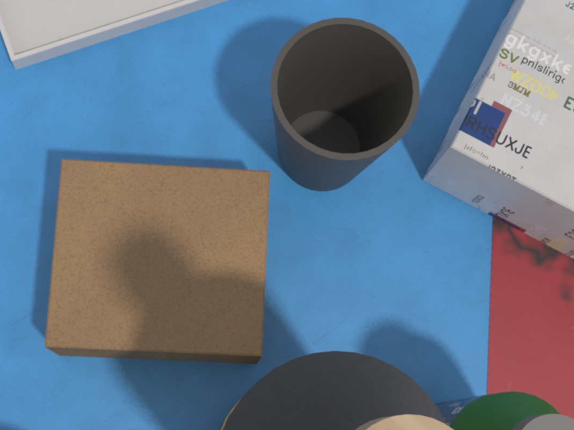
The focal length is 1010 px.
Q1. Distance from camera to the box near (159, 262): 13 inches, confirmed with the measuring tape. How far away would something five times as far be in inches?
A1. 65

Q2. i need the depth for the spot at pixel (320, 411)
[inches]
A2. 7.8

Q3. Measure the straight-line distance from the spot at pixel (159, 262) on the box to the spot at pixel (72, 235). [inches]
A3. 1.2

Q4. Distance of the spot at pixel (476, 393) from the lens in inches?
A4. 14.4

